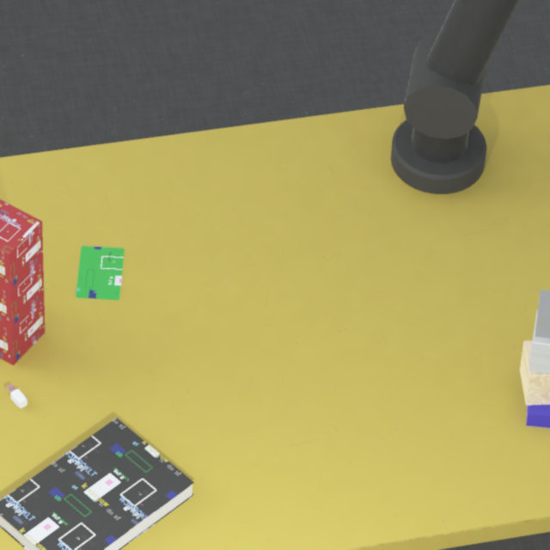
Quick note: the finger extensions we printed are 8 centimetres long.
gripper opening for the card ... 5 centimetres
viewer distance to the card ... 413 centimetres
